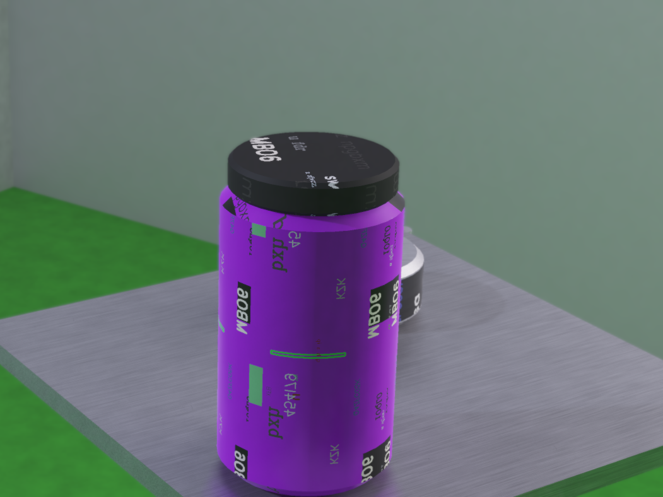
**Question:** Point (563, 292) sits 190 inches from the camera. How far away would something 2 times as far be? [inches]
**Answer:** 380 inches

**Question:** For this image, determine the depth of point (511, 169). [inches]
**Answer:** about 189.2 inches

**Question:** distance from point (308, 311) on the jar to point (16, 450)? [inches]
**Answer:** about 132.3 inches

